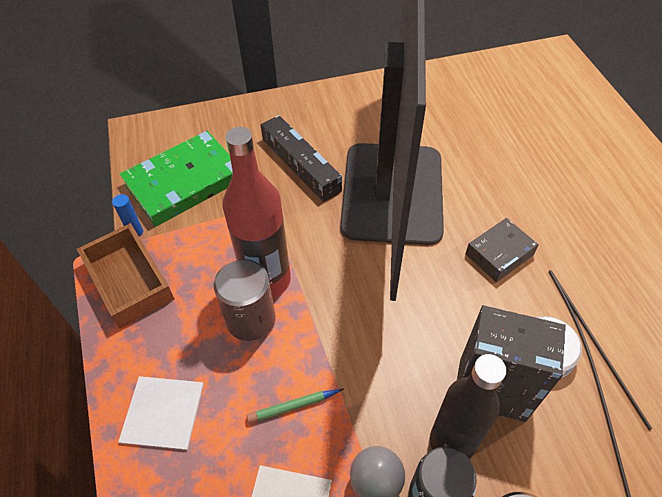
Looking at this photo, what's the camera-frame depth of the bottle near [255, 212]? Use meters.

0.713 m

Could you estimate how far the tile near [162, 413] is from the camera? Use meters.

0.764 m

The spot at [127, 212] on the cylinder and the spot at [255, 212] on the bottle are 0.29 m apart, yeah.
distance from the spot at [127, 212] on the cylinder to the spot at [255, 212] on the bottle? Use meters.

0.29 m

